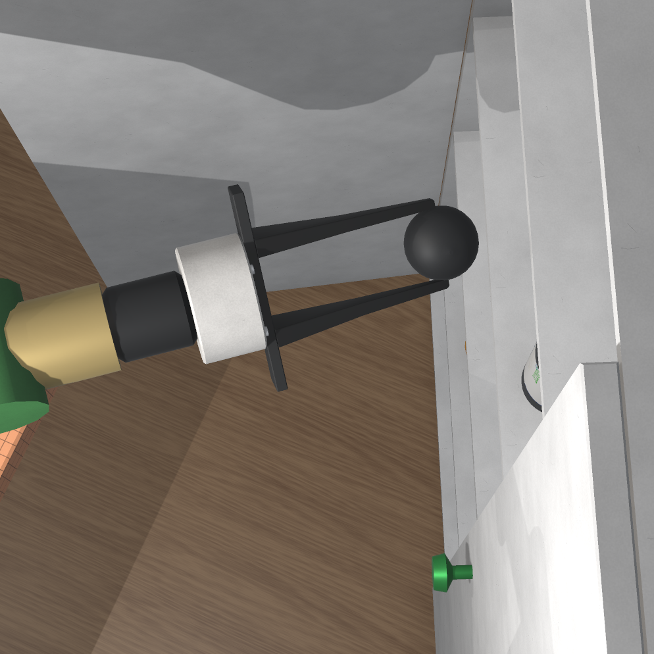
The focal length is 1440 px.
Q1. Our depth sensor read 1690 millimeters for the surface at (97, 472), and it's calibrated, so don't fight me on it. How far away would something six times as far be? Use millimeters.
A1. 10140 millimeters

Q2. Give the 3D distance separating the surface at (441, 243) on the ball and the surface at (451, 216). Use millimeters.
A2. 17 millimeters

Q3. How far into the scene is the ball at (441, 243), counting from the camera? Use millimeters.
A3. 795 millimeters

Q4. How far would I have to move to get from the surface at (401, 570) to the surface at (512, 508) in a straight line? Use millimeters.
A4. 866 millimeters

